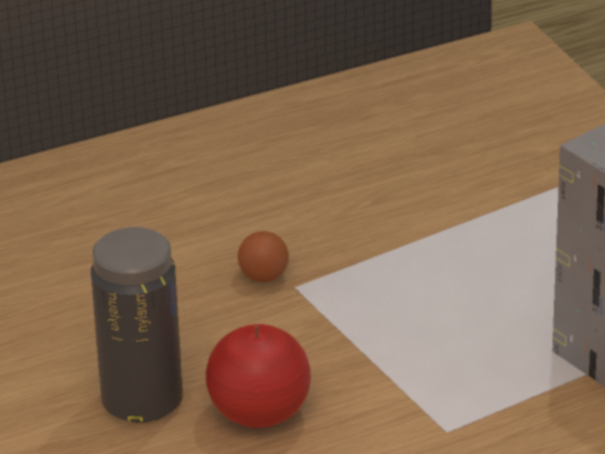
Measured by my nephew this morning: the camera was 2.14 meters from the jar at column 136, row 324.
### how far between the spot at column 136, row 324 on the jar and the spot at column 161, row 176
0.38 meters

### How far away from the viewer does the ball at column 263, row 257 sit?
2.33 meters

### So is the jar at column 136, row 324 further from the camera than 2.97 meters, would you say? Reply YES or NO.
NO

